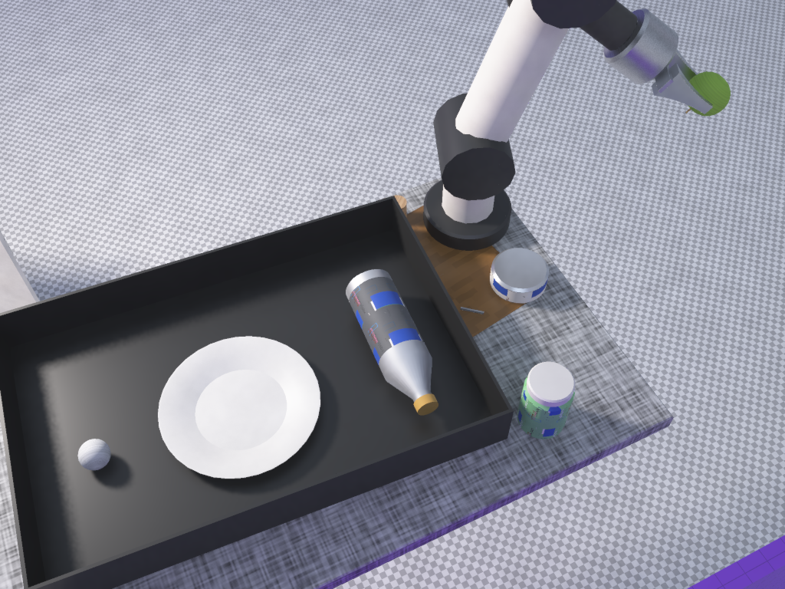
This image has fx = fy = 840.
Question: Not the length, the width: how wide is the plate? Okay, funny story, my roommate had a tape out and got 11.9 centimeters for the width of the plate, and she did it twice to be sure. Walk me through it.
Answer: Real size = 11.9 cm (your figure)
So the width is 11.9 cm.
